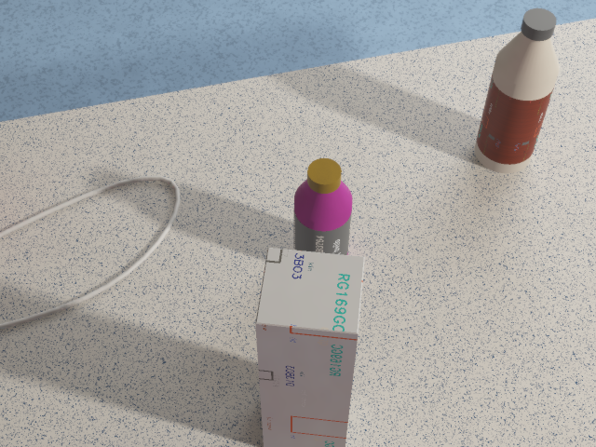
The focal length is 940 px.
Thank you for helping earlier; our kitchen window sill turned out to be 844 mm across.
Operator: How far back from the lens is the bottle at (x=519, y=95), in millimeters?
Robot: 901 millimeters.
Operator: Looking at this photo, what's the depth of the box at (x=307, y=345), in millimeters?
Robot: 656 millimeters.
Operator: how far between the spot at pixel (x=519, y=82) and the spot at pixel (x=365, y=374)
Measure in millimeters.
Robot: 310 millimeters.
